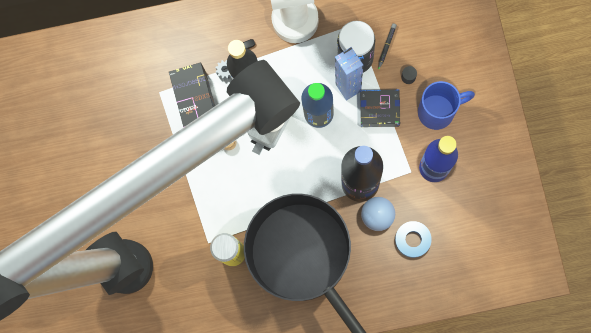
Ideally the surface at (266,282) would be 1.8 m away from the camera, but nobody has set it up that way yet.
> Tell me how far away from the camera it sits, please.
1.73 m from the camera.
